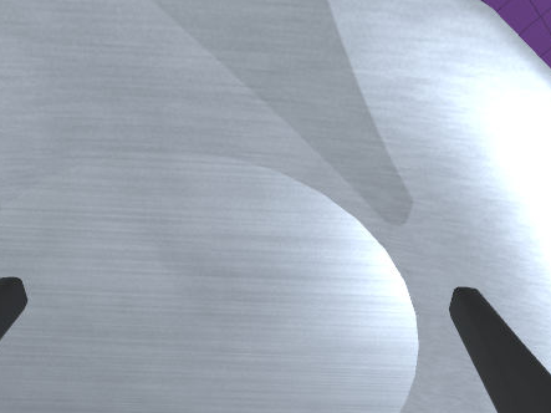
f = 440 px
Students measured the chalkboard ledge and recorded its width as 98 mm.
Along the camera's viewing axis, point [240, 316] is 142 mm out.
